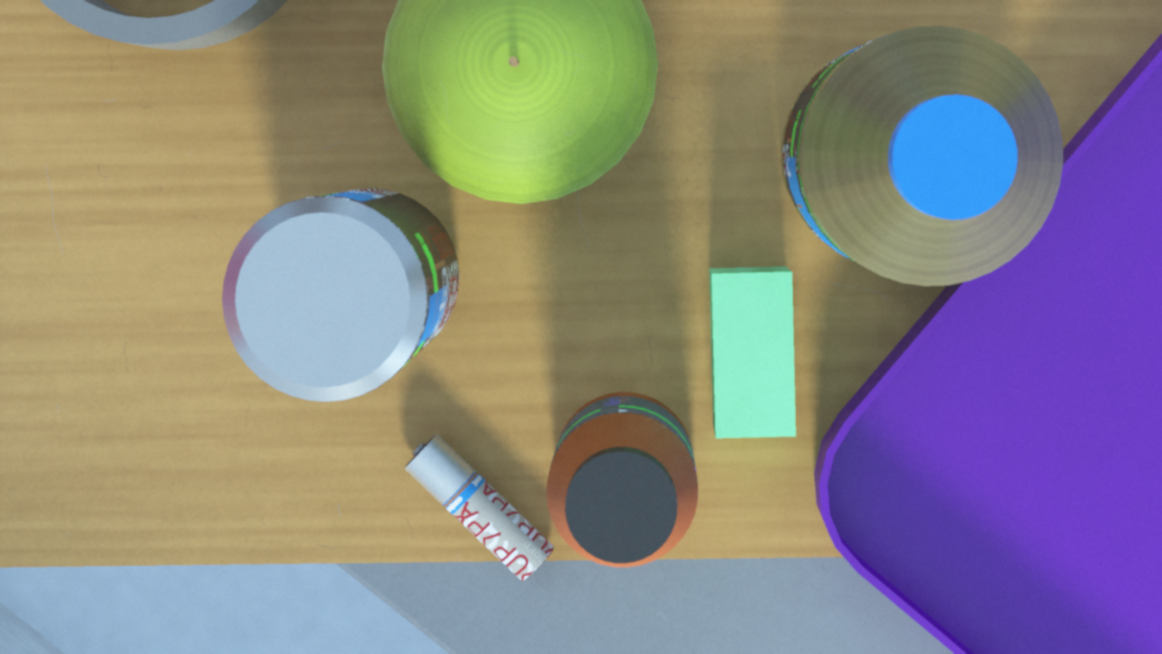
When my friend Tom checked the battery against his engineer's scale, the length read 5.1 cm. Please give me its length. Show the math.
Real size ≈ 5.1 cm (as stated)
So the length is 5.1 cm.
